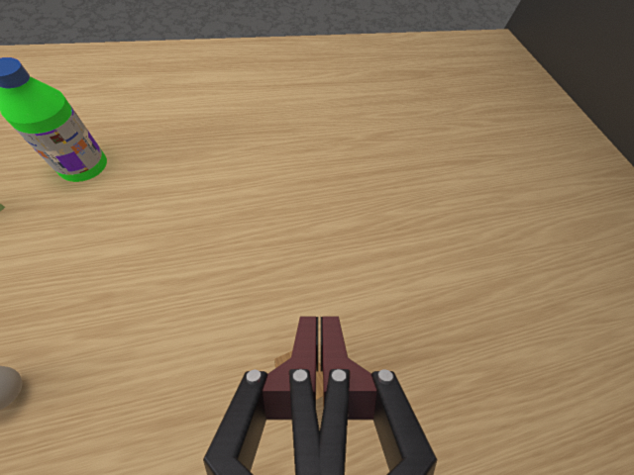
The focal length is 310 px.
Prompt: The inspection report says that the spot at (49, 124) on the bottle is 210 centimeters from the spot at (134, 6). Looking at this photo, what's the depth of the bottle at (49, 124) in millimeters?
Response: 332

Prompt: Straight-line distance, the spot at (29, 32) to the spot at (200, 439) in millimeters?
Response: 2303

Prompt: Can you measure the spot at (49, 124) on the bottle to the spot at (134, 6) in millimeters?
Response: 2100

